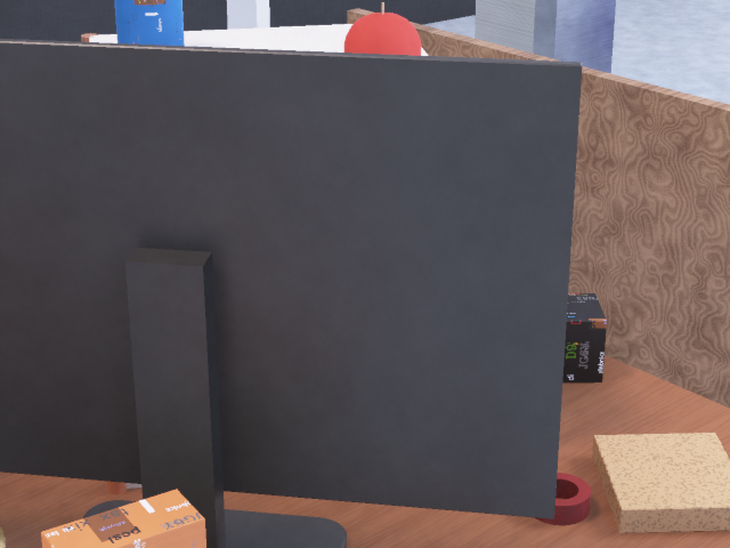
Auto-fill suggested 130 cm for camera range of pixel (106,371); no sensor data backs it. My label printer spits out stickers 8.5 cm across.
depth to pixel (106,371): 106.1 cm
